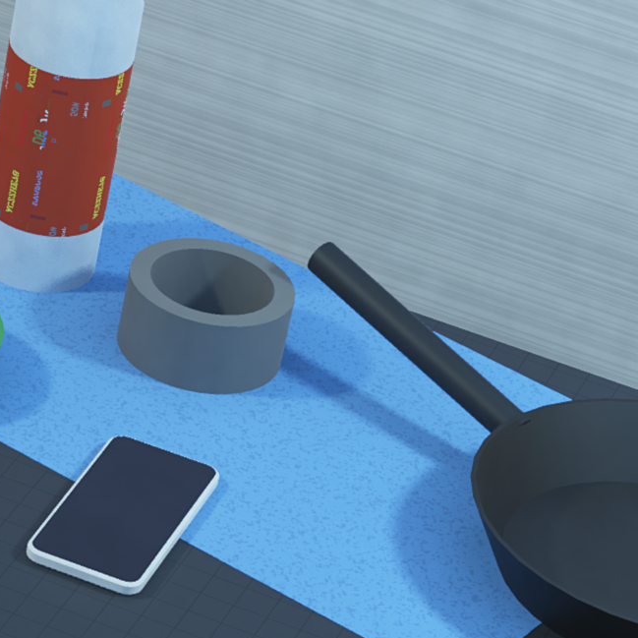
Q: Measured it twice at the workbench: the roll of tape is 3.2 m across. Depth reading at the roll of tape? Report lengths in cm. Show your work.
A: 3.2 m can't be right, so I'll go by the picture.
Real size ≈ 9.9 cm
Edge pixels: (124, 300), (287, 332)
Apparent size = √((287 - 124)² + (332 - 300)²) = 166 px
Focal length ≈ 4020 px
Depth = focal length · real size / apparent size = 4020 · 9.9 / 166 = 239.7 cm
